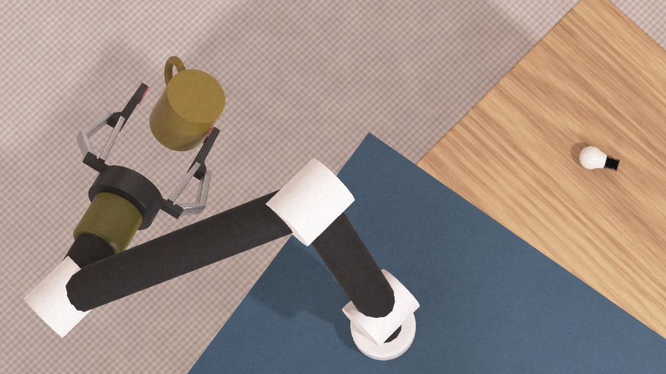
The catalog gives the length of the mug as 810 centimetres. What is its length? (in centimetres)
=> It looks closer to 10 centimetres, so I'd double-check that 810 centimetres.
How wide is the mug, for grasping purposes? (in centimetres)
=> That'd be about 7 centimetres.
